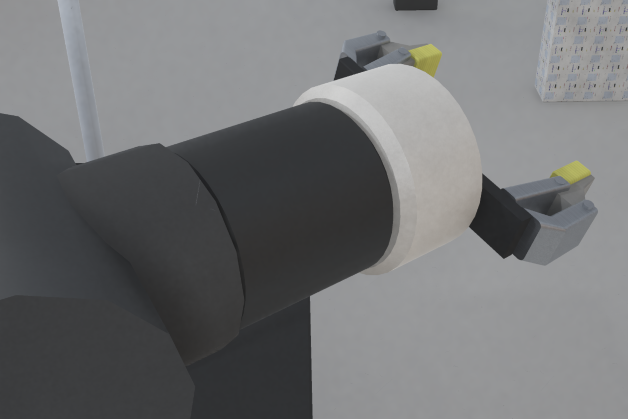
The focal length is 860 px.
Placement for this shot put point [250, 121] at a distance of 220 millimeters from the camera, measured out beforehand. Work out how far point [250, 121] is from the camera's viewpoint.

220 millimeters

